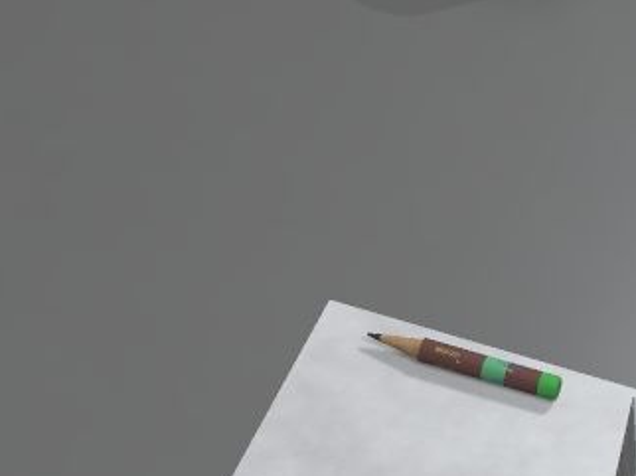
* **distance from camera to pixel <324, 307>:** 218 cm.
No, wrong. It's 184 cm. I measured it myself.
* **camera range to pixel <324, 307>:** 184 cm.
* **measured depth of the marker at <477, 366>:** 180 cm.
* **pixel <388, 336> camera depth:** 181 cm.
